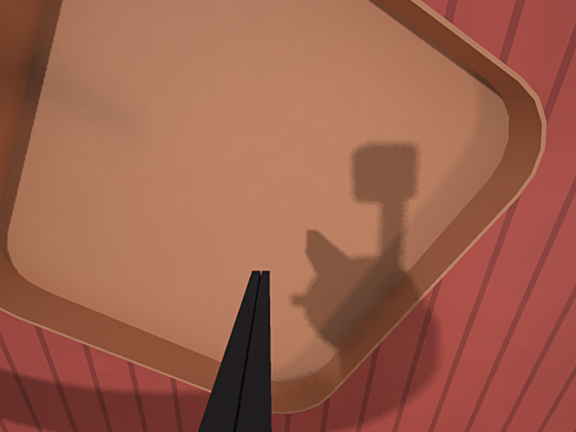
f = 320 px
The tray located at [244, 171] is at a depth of 19.8 centimeters.
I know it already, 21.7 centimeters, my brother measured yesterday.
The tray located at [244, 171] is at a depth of 21.7 centimeters.
